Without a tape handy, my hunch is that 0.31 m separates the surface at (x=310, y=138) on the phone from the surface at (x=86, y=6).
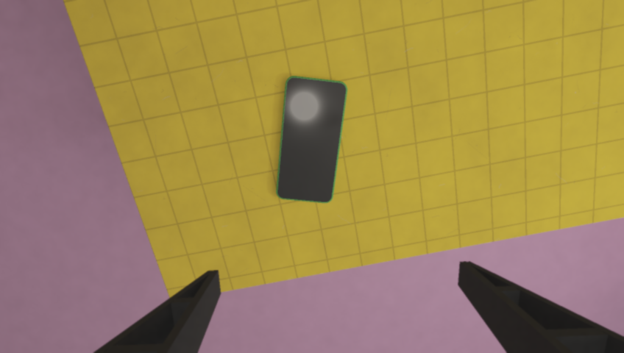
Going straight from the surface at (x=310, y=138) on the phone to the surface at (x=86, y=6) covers 0.28 m.
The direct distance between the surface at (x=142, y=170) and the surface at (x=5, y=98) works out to 0.98 m.
